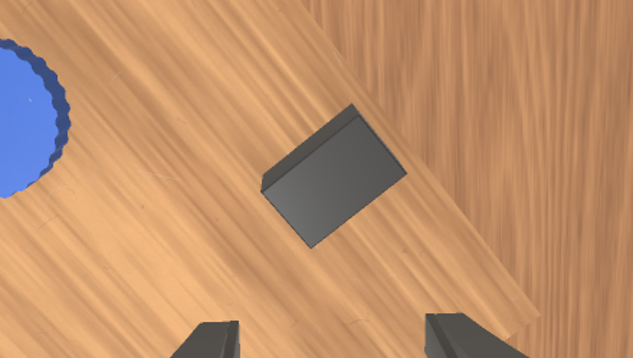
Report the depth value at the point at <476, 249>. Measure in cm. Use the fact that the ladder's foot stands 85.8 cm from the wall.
26.8 cm
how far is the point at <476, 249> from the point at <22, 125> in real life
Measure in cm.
18.3 cm
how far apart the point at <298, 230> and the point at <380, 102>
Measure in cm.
6 cm
